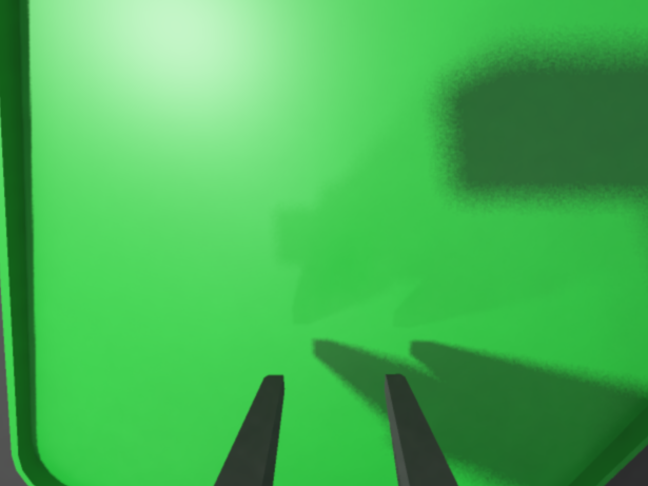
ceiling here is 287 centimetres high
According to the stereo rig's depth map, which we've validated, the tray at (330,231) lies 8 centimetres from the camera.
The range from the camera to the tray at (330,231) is 8 centimetres.
